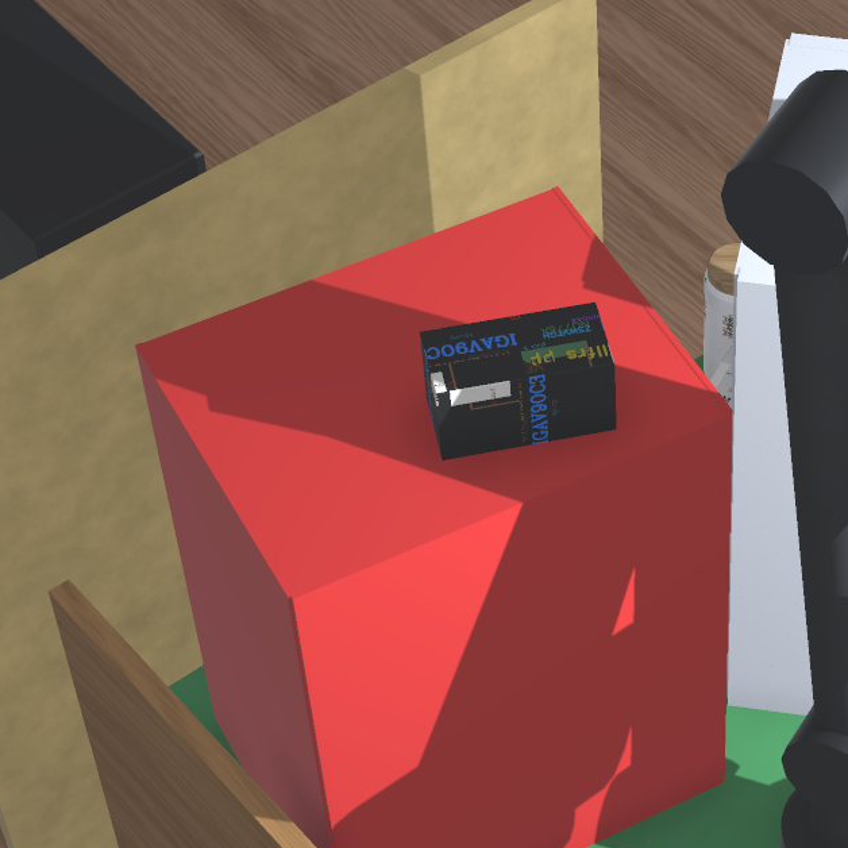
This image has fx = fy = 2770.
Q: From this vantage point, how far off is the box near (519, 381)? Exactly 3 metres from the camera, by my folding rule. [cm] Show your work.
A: Depth ~ 300.0 cm, as given
There's nothing to calculate: the depth is 300.0 cm.
